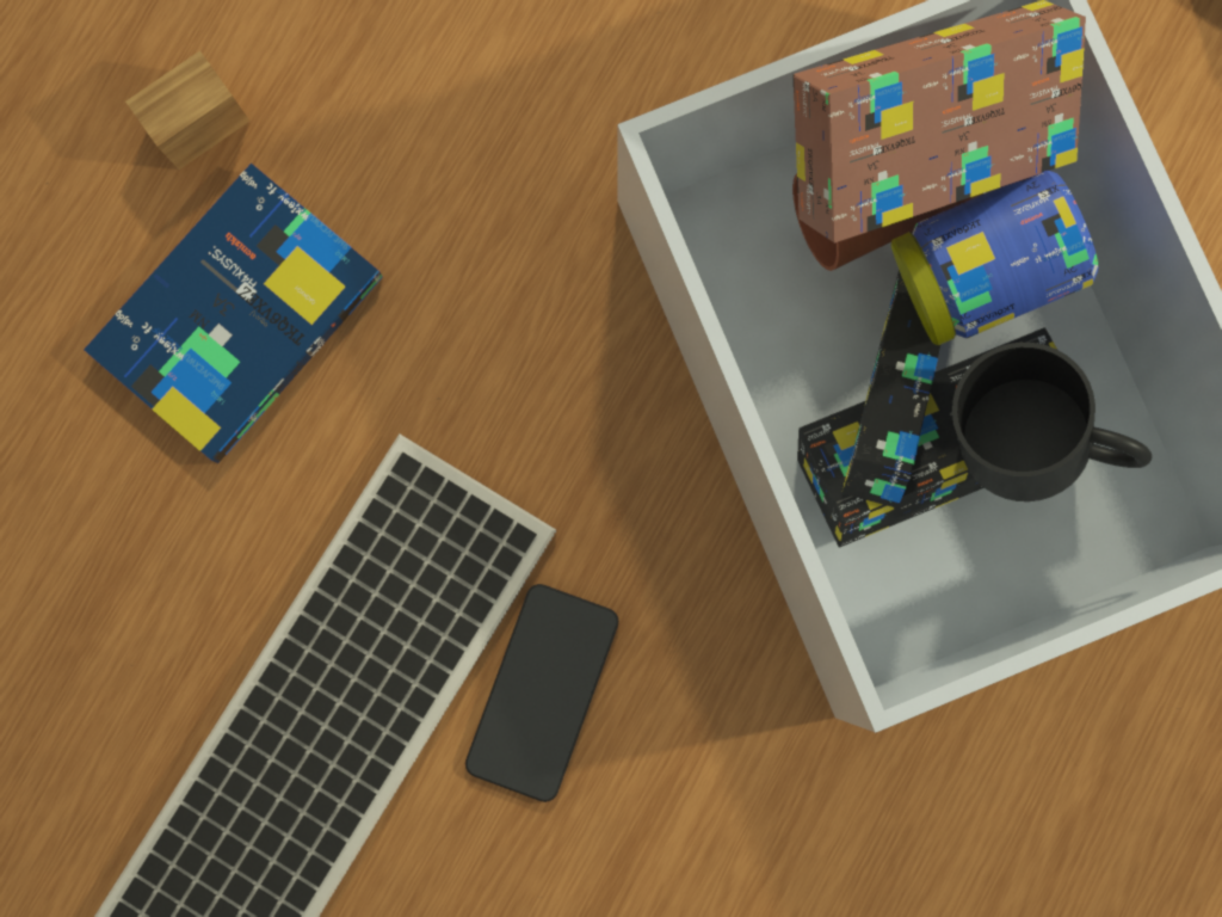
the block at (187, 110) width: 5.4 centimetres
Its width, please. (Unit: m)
0.054m
